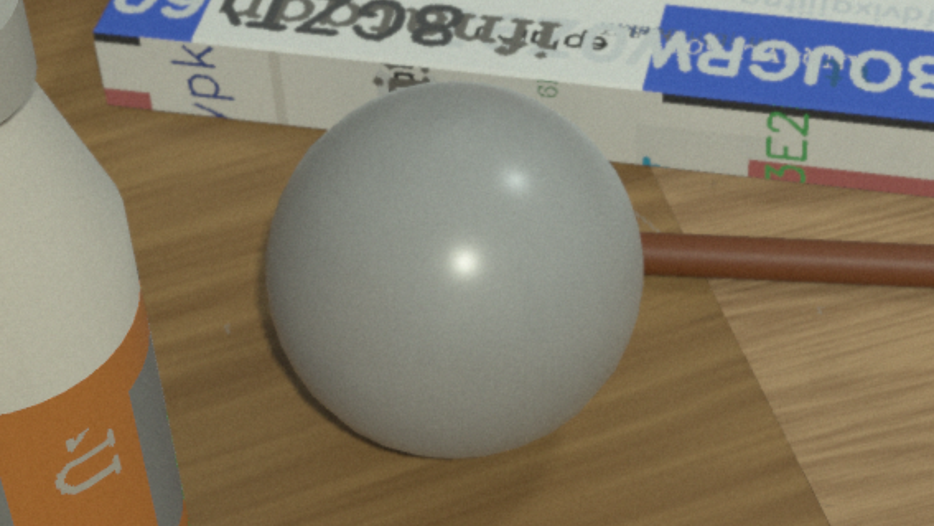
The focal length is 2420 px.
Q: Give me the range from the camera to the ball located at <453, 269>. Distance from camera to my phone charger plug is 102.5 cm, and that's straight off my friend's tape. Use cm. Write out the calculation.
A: Physical span ≈ 6.5 cm
Edge pixels: (266, 269), (641, 269)
Span in the image = 641 - 266 = 375 px
Depth = focal length × physical span / span in the image = 2420 × 6.5 / 375 = 41.9 cm
